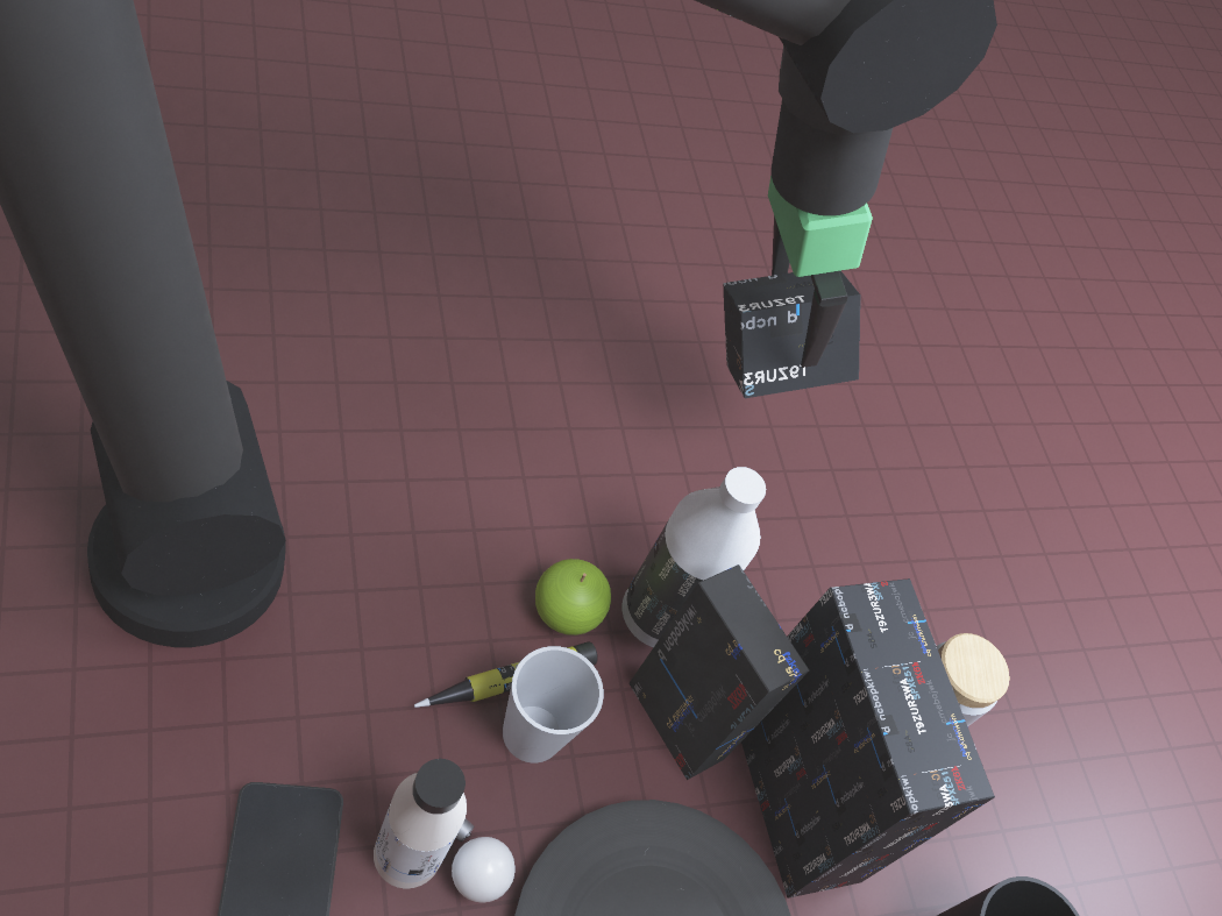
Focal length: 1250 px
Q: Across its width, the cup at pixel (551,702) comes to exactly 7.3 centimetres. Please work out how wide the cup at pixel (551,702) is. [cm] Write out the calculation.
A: Physical size ≈ 7.3 cm, as given
So the width is 7.3 cm.
